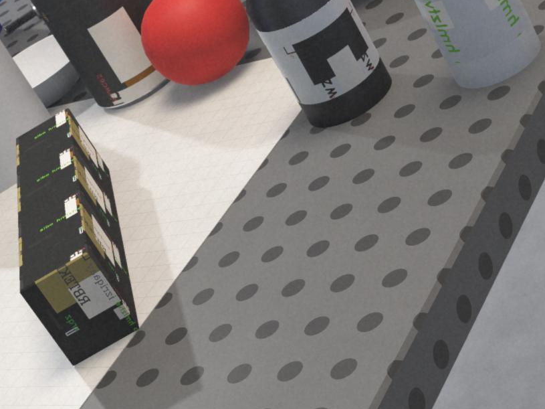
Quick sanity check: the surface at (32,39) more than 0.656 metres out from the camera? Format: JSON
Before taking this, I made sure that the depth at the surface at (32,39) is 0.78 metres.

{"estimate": true}

